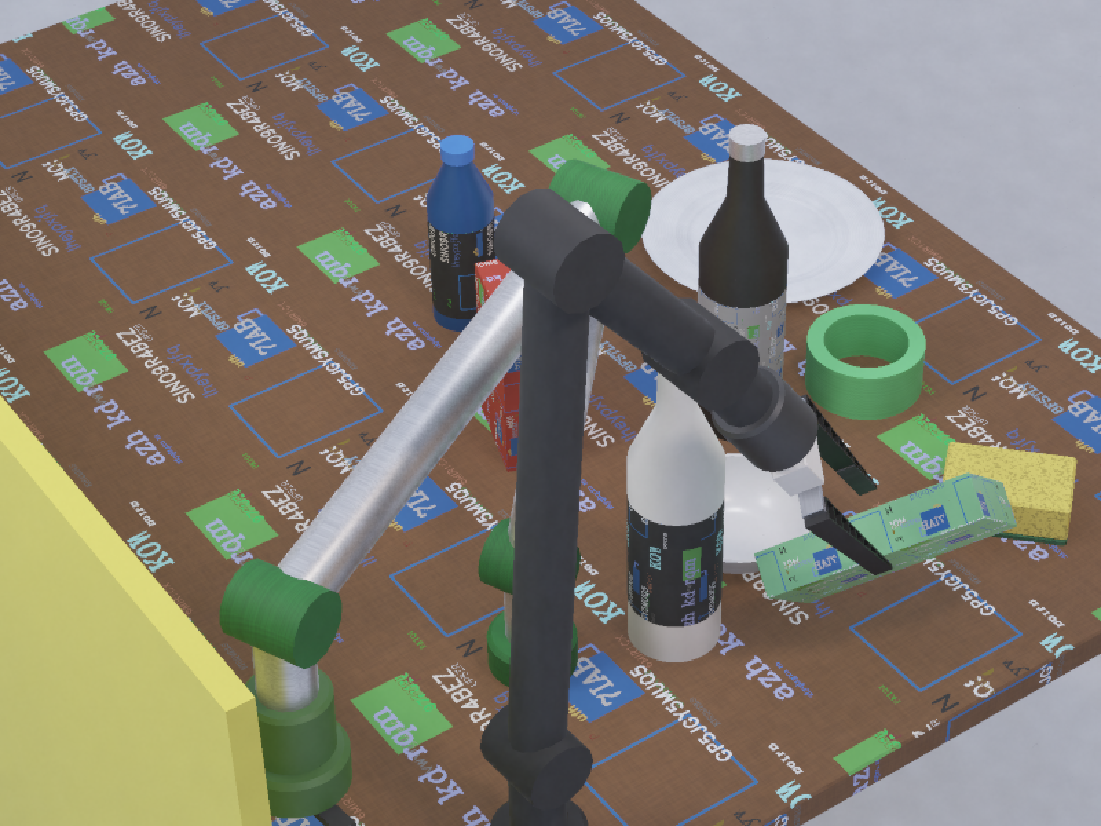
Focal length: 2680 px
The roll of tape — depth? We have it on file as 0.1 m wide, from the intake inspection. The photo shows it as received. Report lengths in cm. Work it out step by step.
Physical span ≈ 10.0 cm (your figure)
Edges: (807, 358), (922, 365)
Span in the image = √((922 - 807)² + (365 - 358)²) = 115 px
Distance = focal length · physical span / span in the image = 2680 · 10.0 / 115 = 233.0 cm
